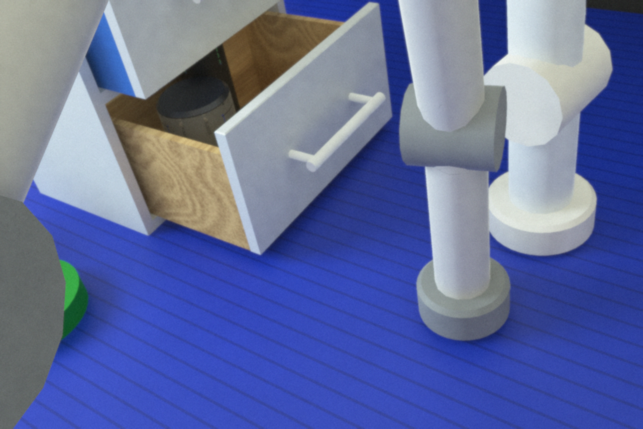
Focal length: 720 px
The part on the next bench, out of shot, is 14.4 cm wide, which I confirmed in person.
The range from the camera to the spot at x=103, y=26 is 59.9 cm.
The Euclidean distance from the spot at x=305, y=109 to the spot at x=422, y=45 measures 27.5 cm.
